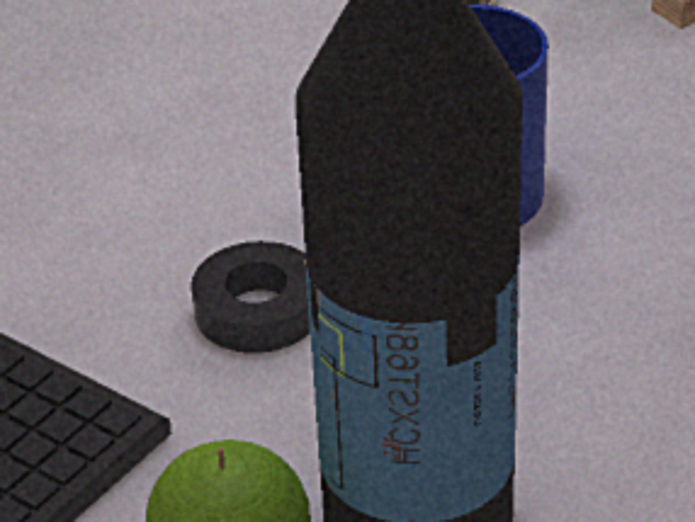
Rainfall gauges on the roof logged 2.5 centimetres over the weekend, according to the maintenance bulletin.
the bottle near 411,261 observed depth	78.4 centimetres
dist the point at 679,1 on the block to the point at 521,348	31 centimetres
